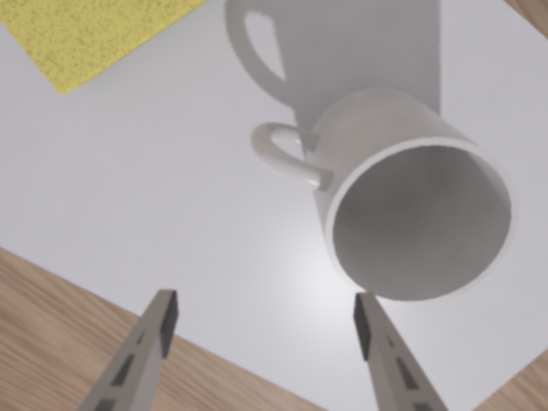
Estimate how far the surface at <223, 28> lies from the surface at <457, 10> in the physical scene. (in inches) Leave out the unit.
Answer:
5
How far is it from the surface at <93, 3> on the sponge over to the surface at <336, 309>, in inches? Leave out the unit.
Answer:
9
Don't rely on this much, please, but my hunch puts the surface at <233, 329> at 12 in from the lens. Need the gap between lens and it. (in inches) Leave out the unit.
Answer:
13
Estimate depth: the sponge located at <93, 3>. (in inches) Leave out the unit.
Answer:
8
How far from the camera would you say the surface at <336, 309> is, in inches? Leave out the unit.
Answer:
13
